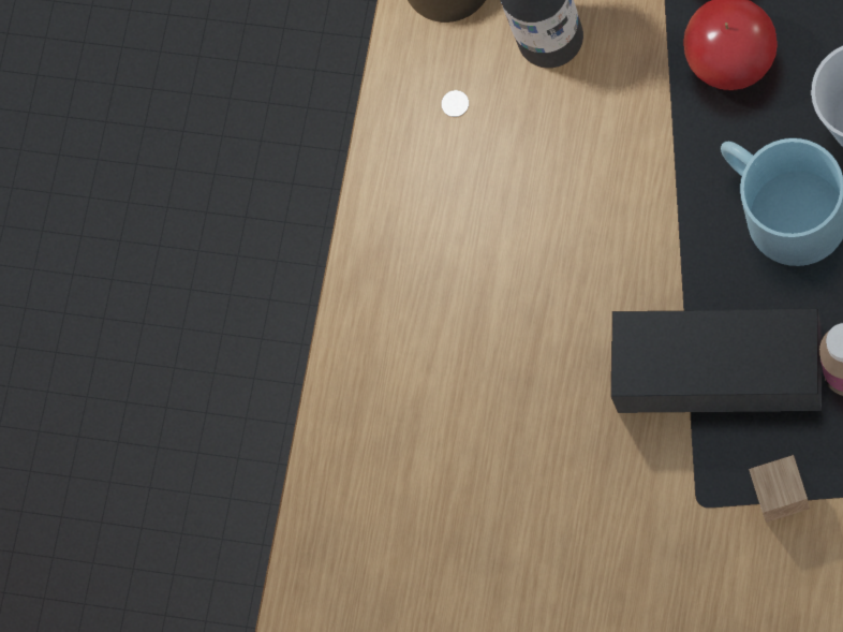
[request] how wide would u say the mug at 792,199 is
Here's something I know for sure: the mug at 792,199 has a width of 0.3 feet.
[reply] 0.3 feet
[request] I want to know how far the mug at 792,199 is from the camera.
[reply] 9.5 feet
